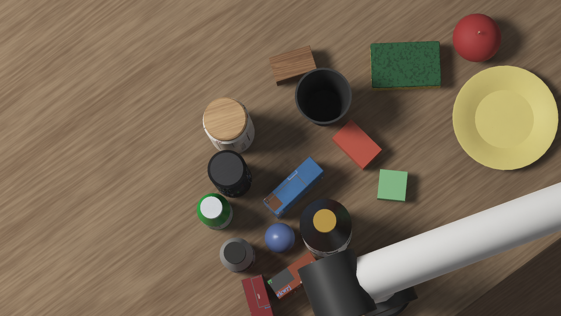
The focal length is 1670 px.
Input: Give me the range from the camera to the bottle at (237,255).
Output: 2.28 m or so.
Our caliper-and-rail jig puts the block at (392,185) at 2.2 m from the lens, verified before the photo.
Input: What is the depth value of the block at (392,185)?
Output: 2.2 m.
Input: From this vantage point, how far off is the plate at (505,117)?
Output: 2.22 m from the camera.
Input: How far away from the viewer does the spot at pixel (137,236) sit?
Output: 2.23 m from the camera.
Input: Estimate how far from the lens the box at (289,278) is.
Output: It's 2.13 m away.
